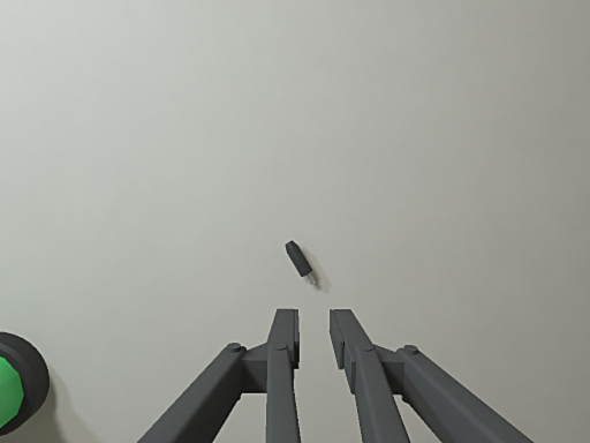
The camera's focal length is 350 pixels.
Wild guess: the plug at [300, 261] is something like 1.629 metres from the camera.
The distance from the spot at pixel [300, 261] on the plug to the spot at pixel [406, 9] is 0.234 metres.
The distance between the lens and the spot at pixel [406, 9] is 0.301 metres.
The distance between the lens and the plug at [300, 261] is 0.305 metres.
